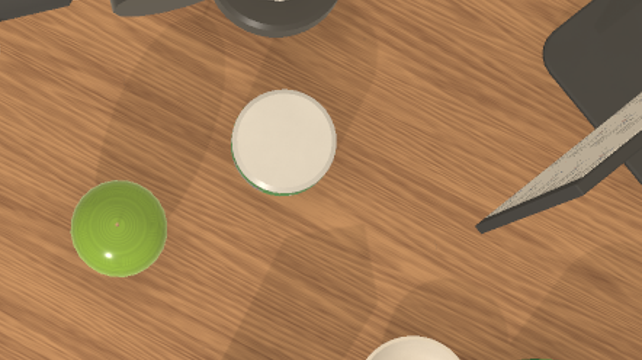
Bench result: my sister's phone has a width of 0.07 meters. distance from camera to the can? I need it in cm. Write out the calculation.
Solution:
Physical size ≈ 8.5 cm
Opposite edges: (231, 142), (336, 142)
Size in pixels = 336 − 231 = 105 px
Focal length ≈ 1600 px
Distance = focal length × physical size / size in pixels = 1600 × 8.5 / 105 = 129.5 cm
